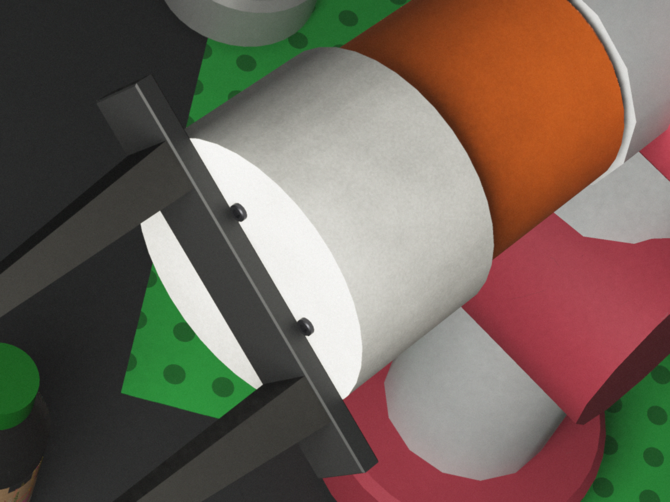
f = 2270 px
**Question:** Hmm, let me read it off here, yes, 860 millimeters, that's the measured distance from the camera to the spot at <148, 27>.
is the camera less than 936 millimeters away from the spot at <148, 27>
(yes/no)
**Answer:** Yes.

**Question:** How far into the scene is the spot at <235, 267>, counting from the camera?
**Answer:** 456 millimeters.

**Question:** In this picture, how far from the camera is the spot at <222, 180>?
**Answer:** 452 millimeters.

